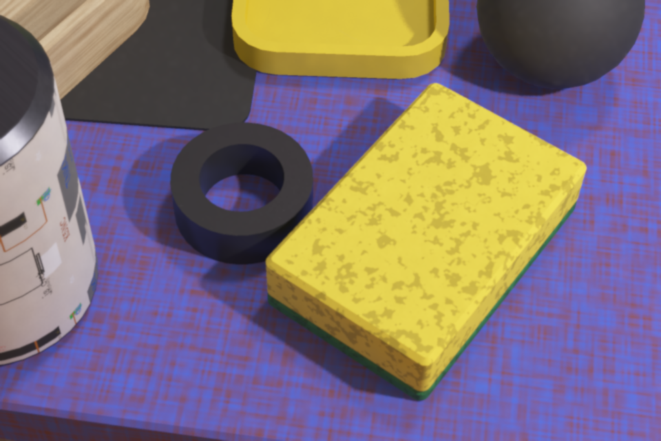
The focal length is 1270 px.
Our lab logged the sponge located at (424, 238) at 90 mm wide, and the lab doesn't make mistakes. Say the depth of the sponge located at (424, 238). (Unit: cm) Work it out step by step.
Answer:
True size ≈ 9.0 cm (given)
Edges: (348, 172), (506, 296)
Size in pixels = sqrt((506 - 348)^2 + (296 - 172)^2) = 201 px
Depth = focal length * true size / size in pixels = 1270 * 9.0 / 201 = 56.9 cm
